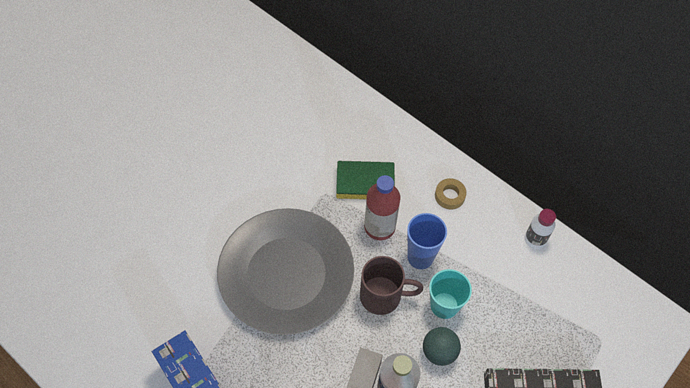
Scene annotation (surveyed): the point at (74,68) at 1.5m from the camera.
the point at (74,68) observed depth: 1.5m
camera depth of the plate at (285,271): 1.29m
